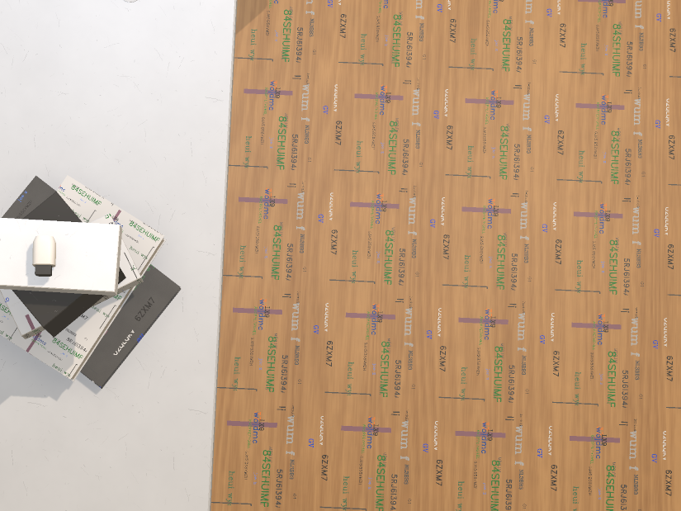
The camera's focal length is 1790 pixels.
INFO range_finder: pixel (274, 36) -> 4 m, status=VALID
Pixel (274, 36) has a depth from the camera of 4 m.
